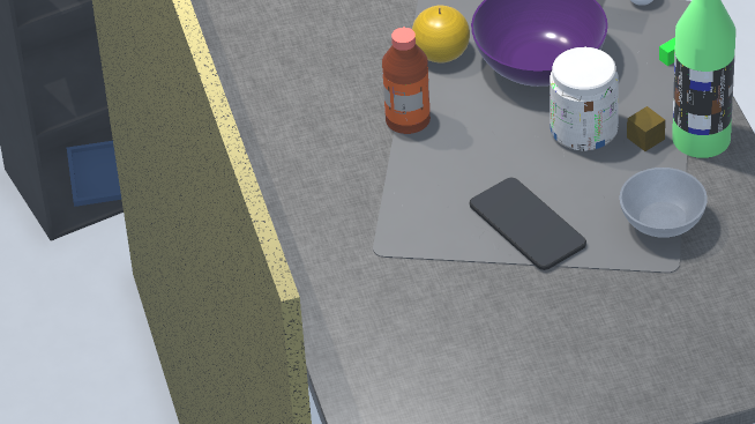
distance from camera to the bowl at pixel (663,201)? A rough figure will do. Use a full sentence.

The bowl at pixel (663,201) is at a depth of 12 feet.

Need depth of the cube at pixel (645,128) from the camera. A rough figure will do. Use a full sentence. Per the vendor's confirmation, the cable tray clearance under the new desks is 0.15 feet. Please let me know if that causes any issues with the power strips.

The cube at pixel (645,128) is at a depth of 12 feet.

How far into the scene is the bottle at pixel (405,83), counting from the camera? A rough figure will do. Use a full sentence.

The distance between the lens and the bottle at pixel (405,83) is 12 feet.

